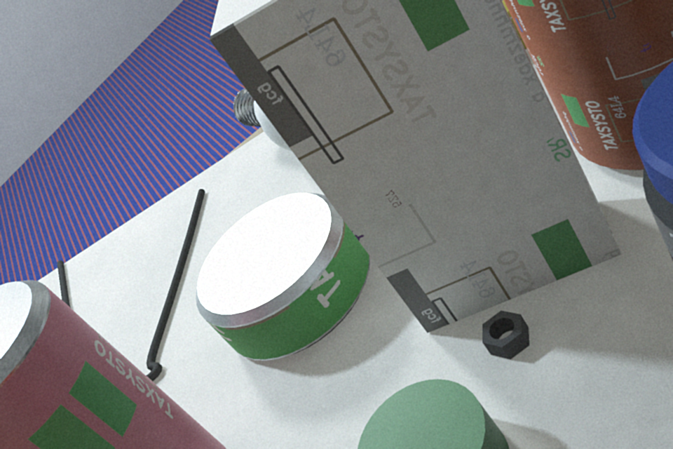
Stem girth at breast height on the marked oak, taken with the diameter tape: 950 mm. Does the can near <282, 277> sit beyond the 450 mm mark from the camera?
no
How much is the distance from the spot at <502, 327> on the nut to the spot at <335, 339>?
86 mm
